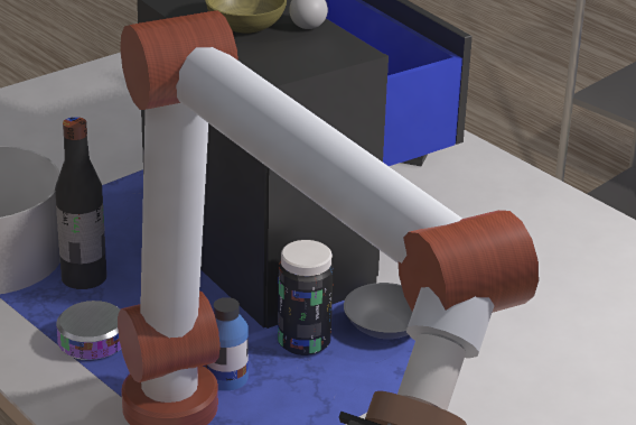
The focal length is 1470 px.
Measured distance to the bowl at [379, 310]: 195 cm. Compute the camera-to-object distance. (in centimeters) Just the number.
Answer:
195
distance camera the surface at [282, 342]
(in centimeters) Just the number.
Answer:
187
